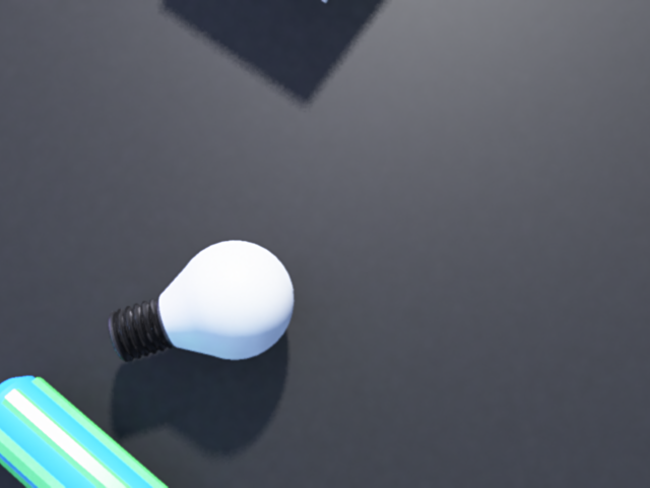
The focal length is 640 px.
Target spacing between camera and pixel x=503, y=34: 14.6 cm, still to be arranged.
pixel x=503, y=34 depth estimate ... 18.5 cm
